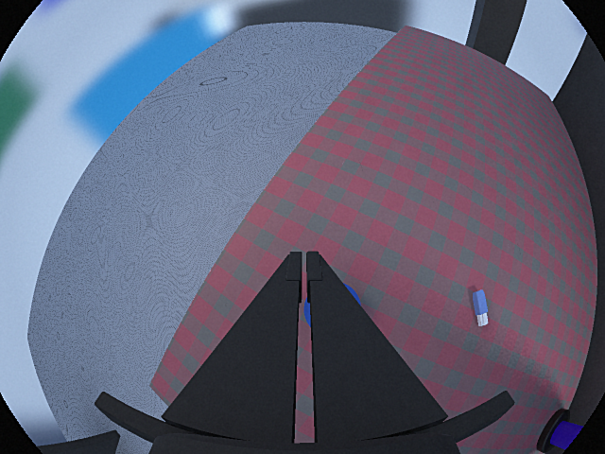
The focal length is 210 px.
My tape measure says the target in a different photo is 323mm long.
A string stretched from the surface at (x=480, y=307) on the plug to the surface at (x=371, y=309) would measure 139mm.
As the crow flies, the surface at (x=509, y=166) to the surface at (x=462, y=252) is 227mm.
